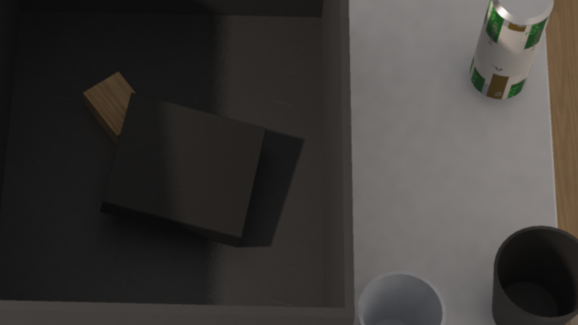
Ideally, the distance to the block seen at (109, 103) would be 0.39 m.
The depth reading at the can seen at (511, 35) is 1.28 m.
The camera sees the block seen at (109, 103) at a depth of 1.33 m.
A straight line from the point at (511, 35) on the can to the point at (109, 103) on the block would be 0.36 m long.
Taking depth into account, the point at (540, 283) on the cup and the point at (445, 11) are 0.29 m apart.
